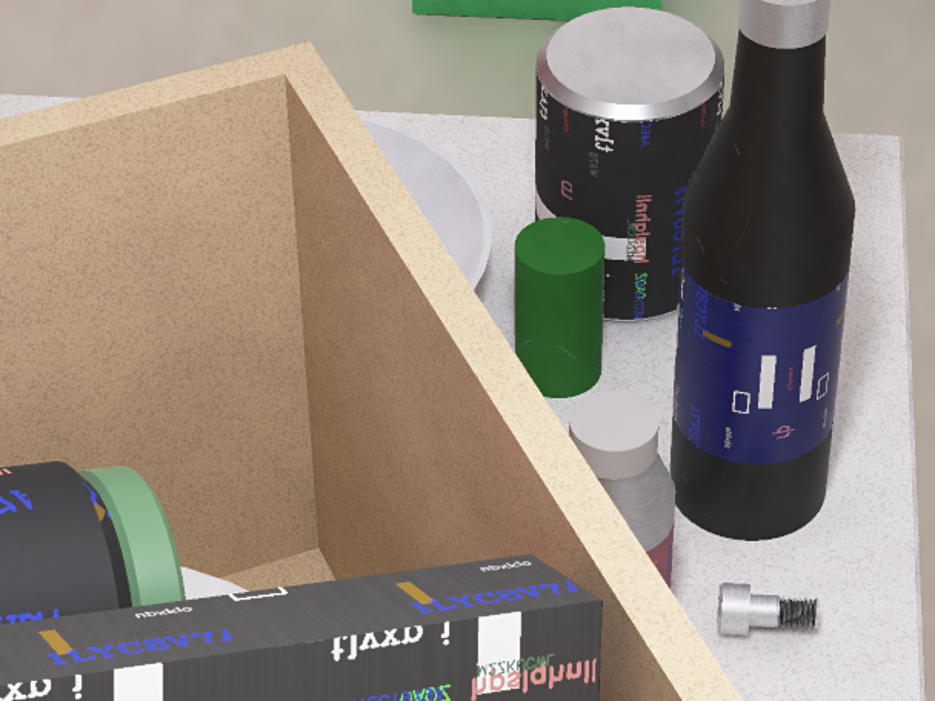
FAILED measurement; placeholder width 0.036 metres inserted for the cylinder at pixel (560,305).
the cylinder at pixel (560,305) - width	0.033 metres
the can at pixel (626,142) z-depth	1.047 metres
